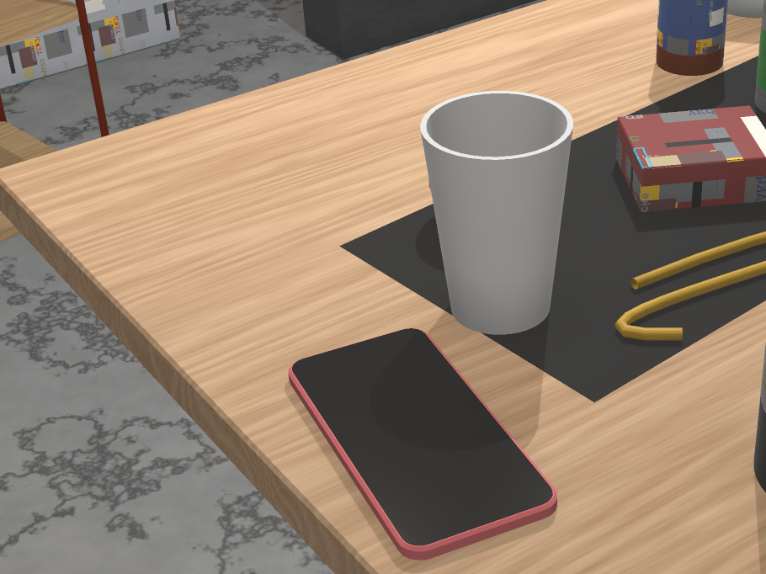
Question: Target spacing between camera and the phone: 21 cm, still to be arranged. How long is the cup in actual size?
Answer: 12.5 cm

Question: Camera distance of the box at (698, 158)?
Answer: 85.8 cm

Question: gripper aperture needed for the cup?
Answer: 6.5 cm

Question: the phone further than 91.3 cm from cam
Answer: no

